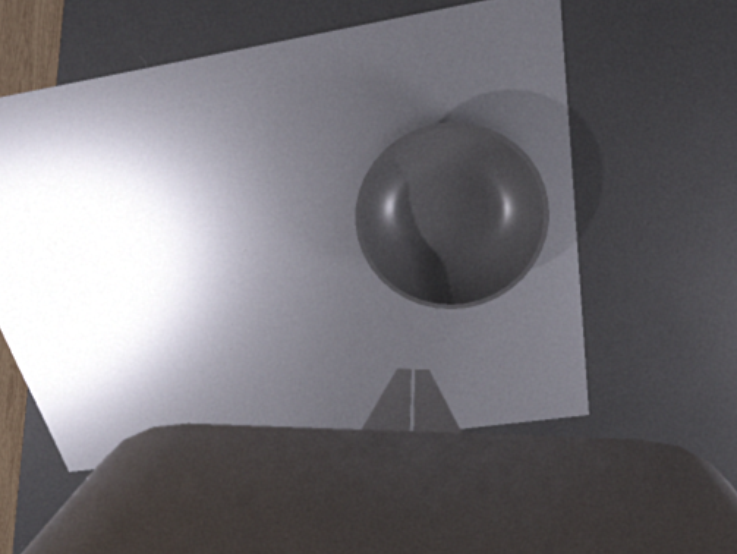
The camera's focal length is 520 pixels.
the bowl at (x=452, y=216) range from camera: 12.3 inches
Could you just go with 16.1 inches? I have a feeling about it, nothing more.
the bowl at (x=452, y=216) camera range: 12.3 inches
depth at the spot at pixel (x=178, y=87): 12.1 inches
